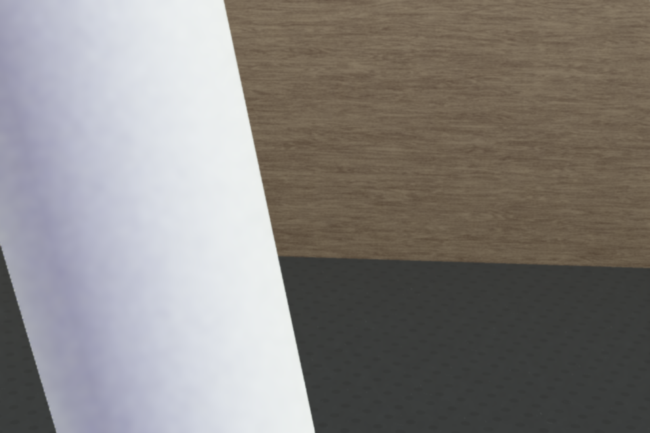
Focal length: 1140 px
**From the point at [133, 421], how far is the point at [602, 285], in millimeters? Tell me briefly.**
About 3113 millimetres, straight-line.

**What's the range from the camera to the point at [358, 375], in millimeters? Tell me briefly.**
2705 millimetres.

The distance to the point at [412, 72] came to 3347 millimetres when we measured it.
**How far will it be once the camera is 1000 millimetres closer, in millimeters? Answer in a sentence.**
That comes to 2347 millimetres.

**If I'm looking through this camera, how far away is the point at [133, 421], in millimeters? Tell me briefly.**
322 millimetres.

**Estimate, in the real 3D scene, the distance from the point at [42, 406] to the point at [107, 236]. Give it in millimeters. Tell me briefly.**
Straight line: 2335 millimetres.

